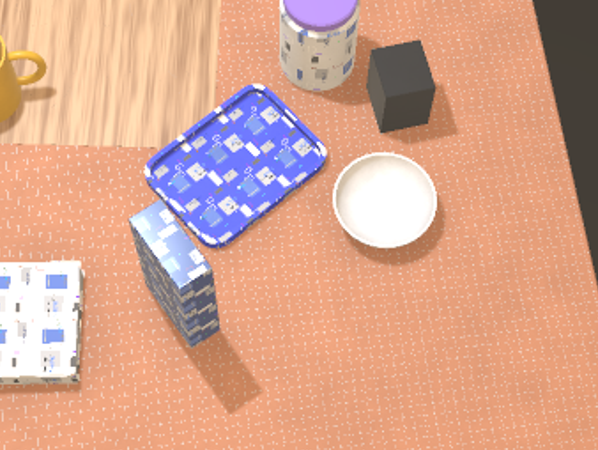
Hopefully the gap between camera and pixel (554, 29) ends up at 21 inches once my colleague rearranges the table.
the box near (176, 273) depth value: 46 inches
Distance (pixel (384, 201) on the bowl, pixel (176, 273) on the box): 12 inches
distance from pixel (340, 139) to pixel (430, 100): 5 inches
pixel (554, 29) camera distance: 96 inches
